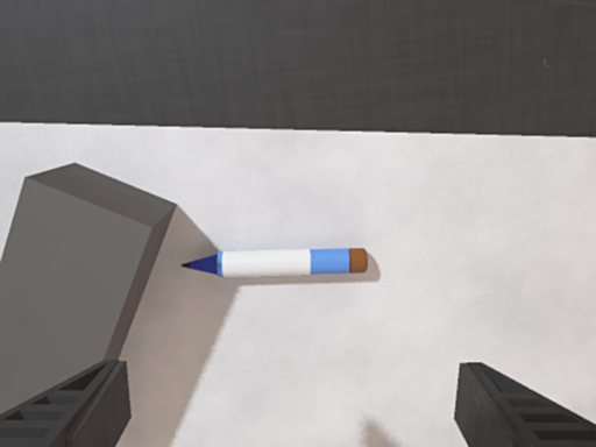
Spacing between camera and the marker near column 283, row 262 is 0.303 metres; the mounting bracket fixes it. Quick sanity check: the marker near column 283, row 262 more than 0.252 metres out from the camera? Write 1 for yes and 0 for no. 1
